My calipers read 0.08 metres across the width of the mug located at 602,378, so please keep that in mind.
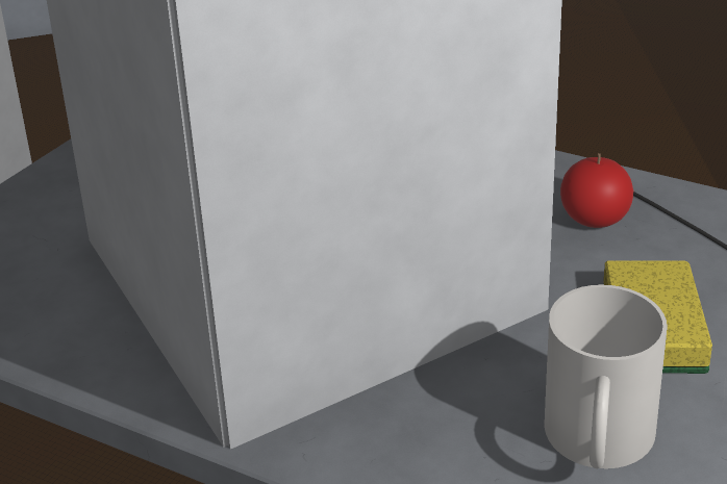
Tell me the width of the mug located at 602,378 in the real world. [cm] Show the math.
Real size = 8.0 cm (from the question)
So the width is 8.0 cm.
